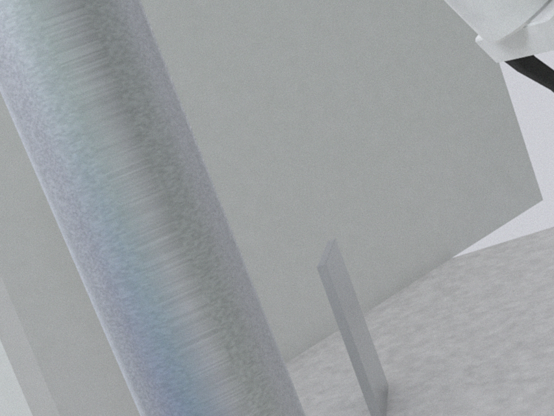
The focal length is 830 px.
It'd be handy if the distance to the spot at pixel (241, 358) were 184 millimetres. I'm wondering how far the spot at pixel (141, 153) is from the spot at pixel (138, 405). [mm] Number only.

73

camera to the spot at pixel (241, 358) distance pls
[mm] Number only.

219

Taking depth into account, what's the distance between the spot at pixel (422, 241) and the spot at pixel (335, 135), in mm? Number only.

789

